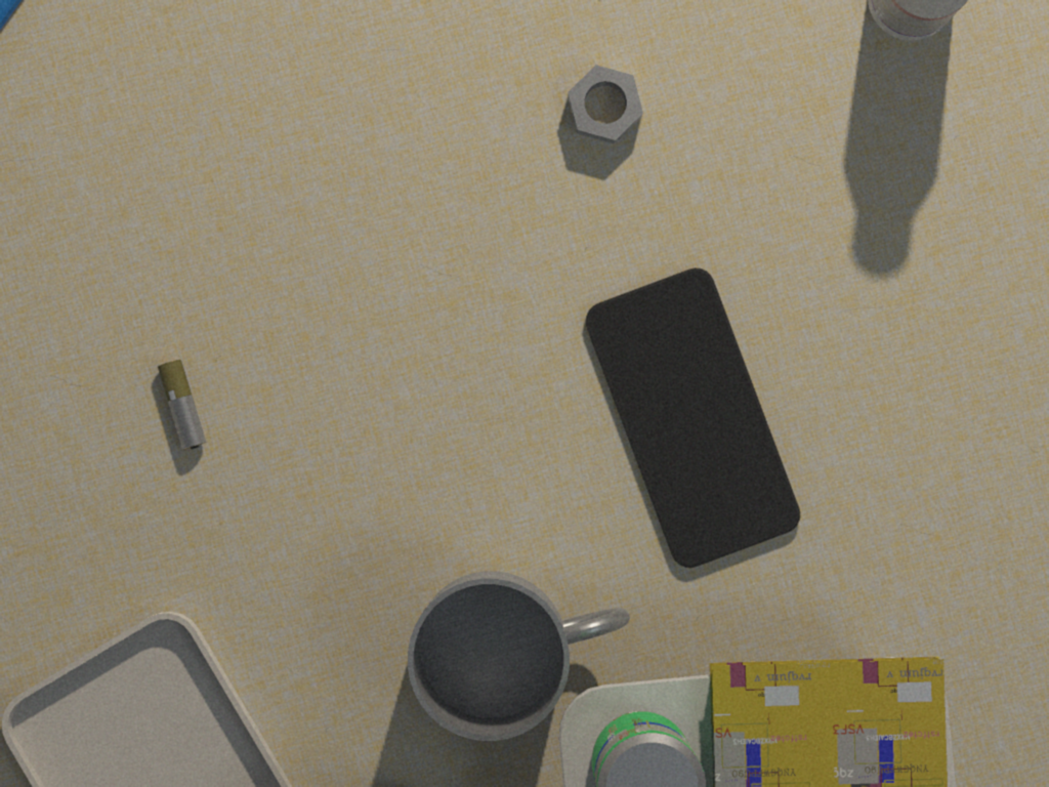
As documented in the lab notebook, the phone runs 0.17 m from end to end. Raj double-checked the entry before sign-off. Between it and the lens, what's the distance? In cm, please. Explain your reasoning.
Real size ≈ 17.0 cm (from the question)
Edge pixels: (643, 285), (742, 549)
Size in pixels = √((742 - 643)² + (549 - 285)²) = 282 px
Focal length ≈ 2850 px
Depth = focal length · real size / size in pixels = 2850 · 17.0 / 282 = 171.8 cm
